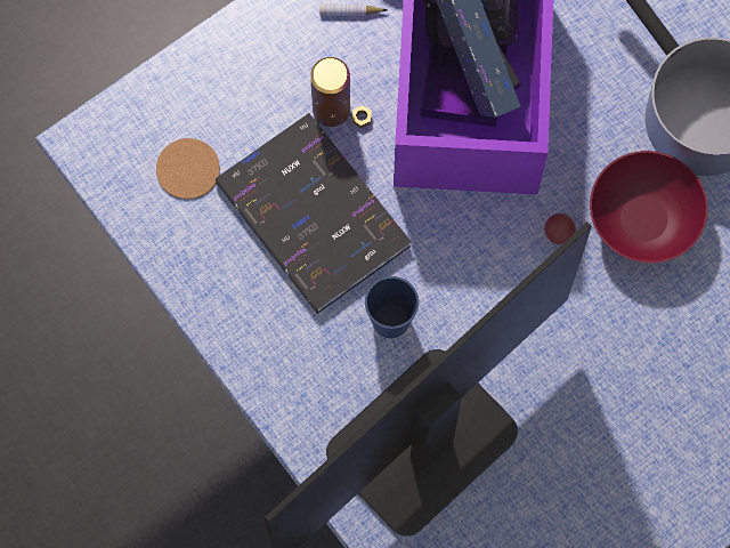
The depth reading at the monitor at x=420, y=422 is 2.7 metres.
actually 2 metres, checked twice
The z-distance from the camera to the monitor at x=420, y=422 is 2 metres.
